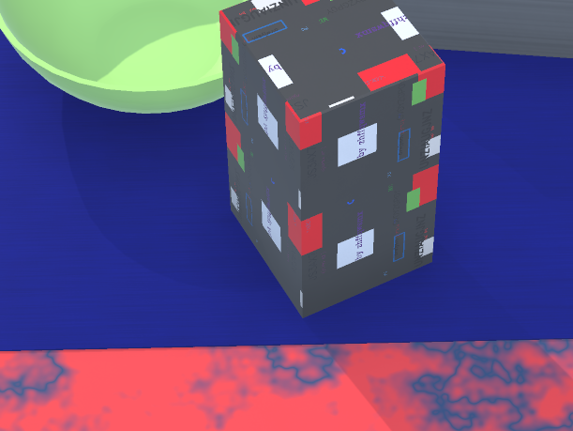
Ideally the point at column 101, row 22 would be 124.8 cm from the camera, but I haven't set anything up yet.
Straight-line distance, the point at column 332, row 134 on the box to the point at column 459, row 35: 19.7 cm.
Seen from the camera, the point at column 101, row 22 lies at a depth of 94.2 cm.
